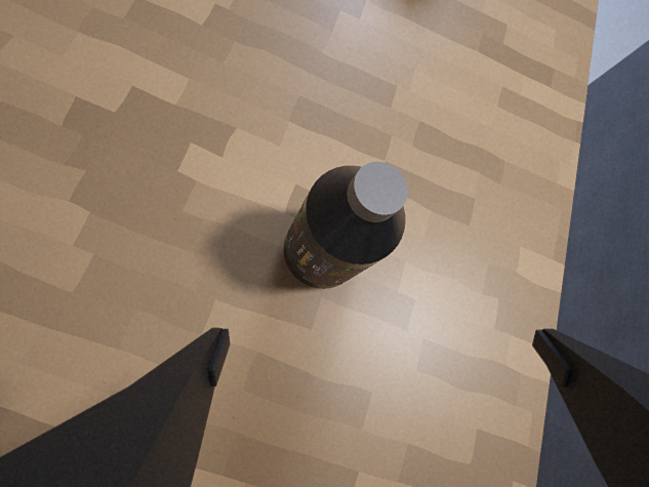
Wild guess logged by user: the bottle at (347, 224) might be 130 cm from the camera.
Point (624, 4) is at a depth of 152.5 cm.
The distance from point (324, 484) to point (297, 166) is 24.9 cm.
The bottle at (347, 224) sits 23.5 cm from the camera.
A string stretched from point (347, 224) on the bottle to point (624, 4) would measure 189.2 cm.
